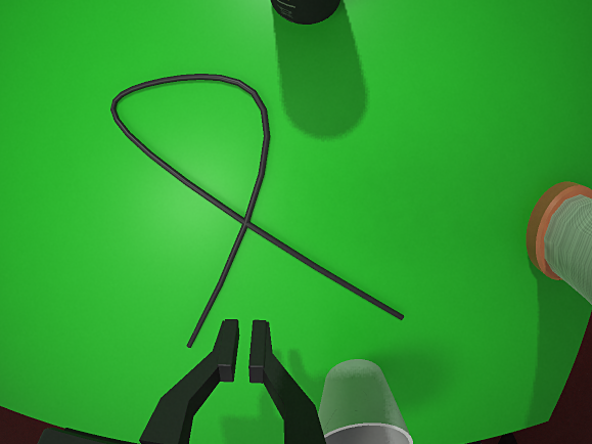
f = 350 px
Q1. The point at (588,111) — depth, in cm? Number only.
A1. 22.6

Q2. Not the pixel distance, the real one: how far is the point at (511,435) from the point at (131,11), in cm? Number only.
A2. 189

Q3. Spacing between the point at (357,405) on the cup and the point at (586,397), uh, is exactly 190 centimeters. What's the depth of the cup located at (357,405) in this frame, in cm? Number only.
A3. 24.5

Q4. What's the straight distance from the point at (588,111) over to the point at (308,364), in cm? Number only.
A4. 37.1

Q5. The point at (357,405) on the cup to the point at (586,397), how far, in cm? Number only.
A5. 190

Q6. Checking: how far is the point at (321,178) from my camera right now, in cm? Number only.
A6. 26.8

